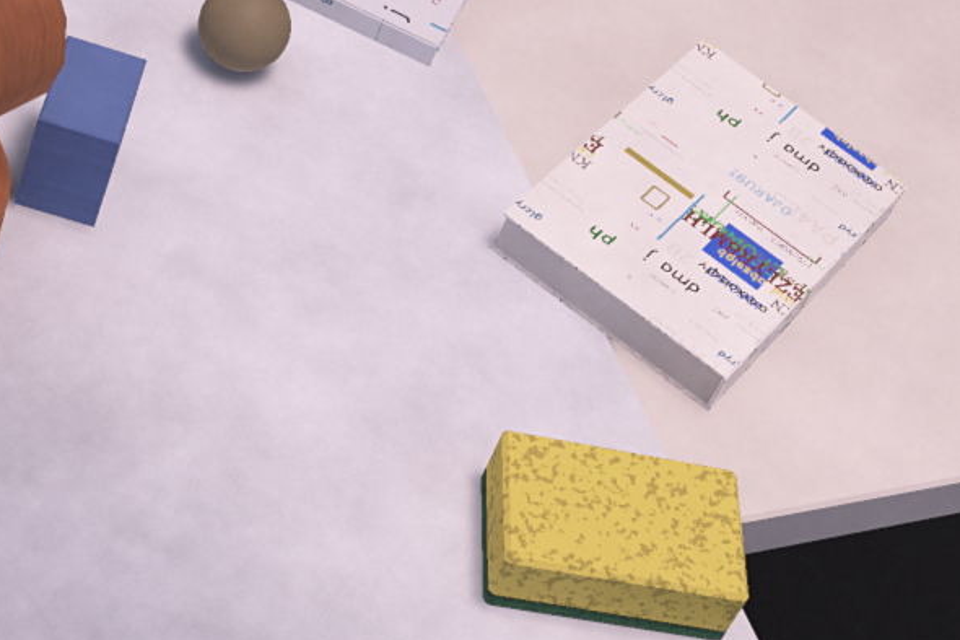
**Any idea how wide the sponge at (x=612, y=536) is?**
0.067 m

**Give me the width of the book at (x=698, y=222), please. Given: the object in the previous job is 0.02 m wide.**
0.121 m

